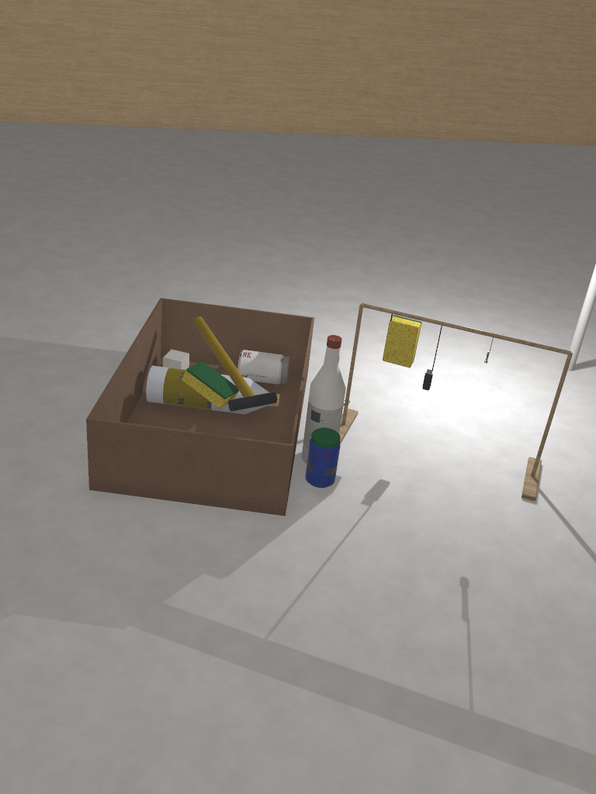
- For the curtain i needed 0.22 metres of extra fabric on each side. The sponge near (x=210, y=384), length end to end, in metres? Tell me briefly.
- 0.12 metres, roughly.
